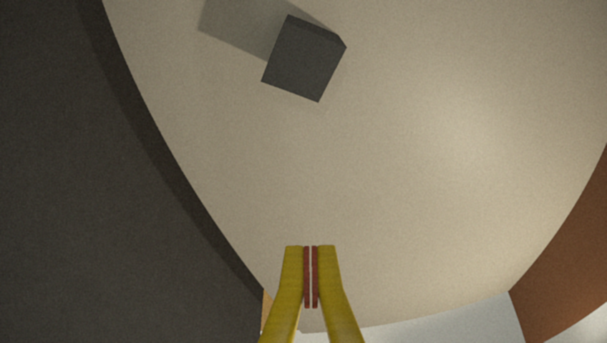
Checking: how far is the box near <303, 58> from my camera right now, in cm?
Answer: 27.6
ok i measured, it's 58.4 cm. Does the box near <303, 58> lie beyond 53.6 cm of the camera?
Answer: Yep.
